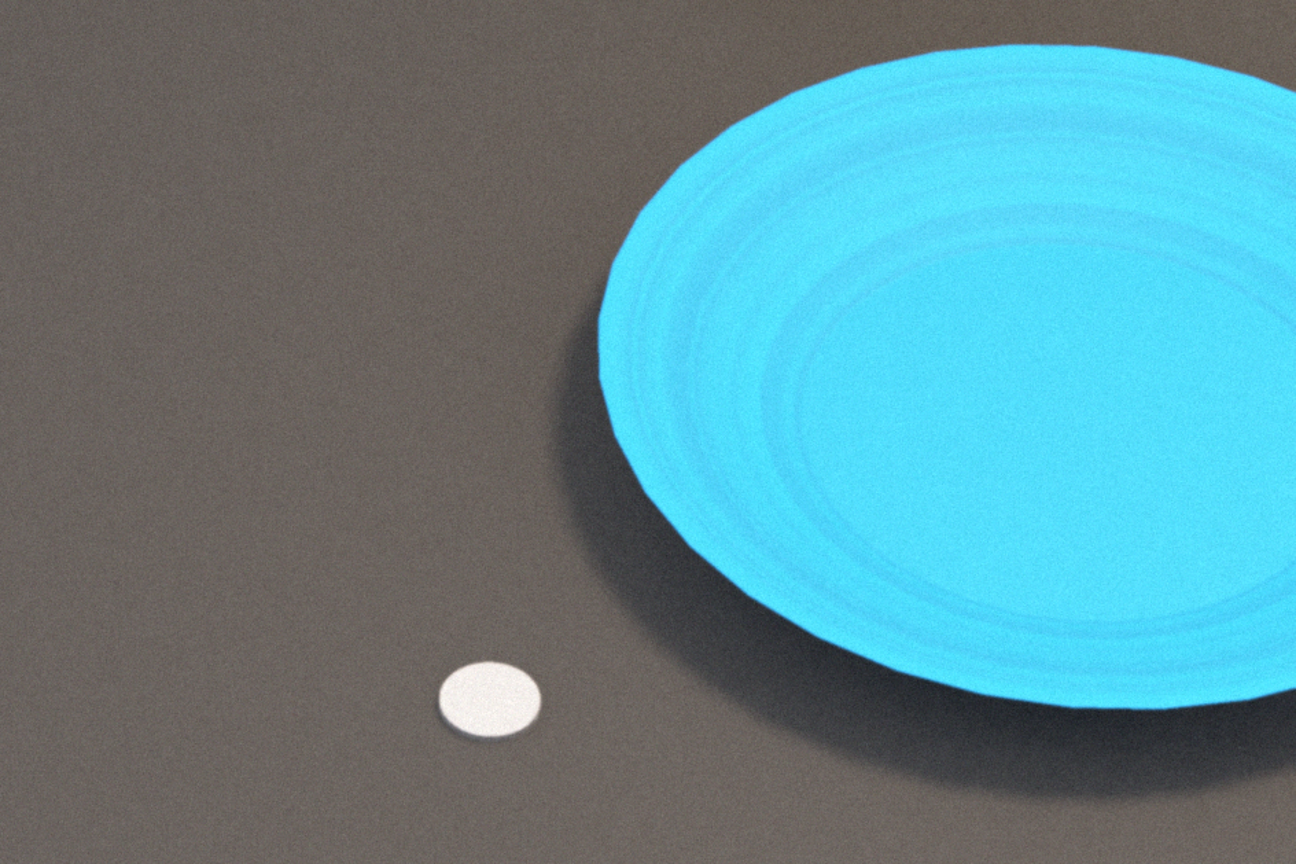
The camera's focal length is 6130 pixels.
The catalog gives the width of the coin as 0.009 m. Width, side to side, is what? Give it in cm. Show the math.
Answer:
Real size = 0.9 cm (from the question)
Answer: 0.9 cm
